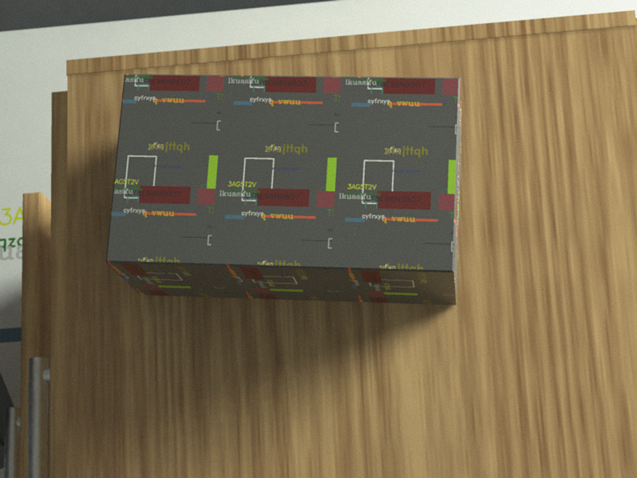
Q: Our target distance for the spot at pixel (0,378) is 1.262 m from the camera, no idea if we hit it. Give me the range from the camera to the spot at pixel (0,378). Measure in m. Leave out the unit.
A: 1.034
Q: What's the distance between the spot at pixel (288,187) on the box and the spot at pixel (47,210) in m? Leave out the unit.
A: 0.334
